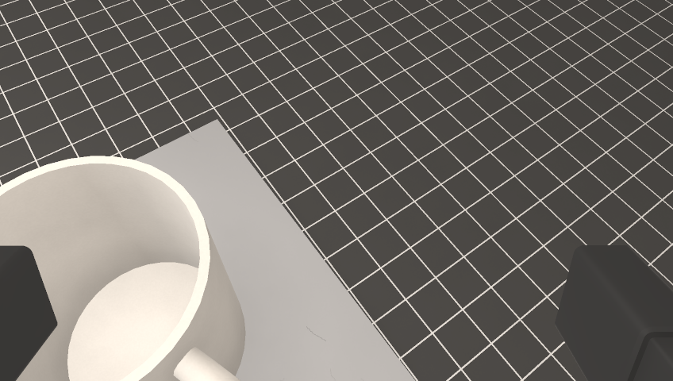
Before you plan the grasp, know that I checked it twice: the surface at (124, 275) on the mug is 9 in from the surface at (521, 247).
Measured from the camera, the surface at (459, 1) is 16 in away.
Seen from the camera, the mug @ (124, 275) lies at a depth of 10 in.
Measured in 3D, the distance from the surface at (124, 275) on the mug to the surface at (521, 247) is 9 in.
